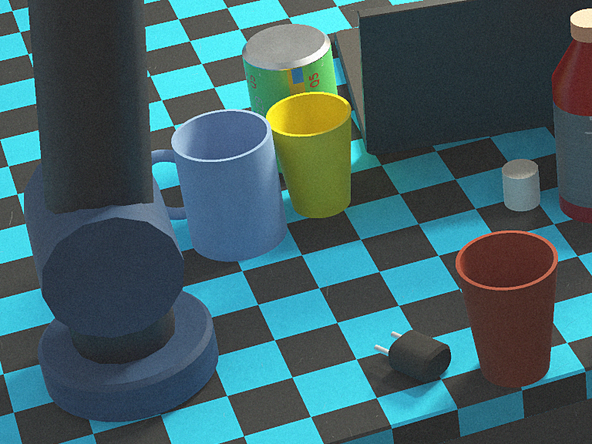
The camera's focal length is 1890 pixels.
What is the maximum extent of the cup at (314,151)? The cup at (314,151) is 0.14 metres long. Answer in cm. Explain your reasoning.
Actual size = 14.0 cm (your figure)
No estimate is needed, so the answer is 14.0 cm.
